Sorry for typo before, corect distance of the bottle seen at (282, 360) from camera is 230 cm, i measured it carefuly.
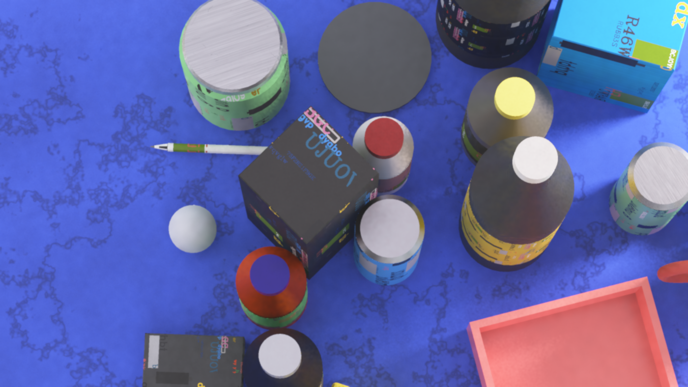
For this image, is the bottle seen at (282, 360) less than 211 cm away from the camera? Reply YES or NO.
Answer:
NO
